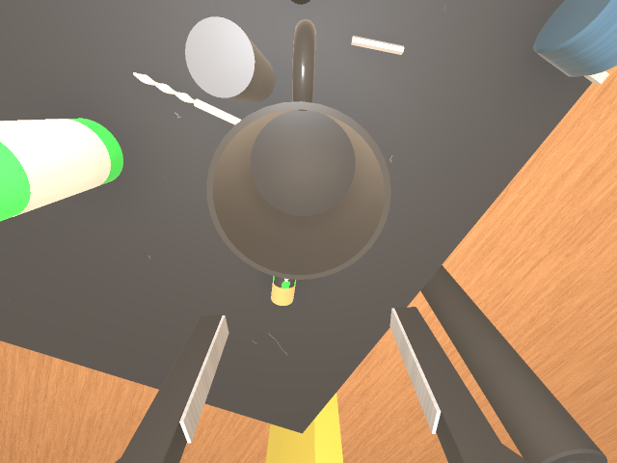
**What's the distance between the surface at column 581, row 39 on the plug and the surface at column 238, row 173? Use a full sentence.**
The 3D distance between the surface at column 581, row 39 on the plug and the surface at column 238, row 173 comes to 20.7 cm.

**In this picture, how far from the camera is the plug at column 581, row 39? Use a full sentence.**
The depth of the plug at column 581, row 39 is 14.6 cm.

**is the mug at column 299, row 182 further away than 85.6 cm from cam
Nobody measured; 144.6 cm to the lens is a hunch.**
Nope.

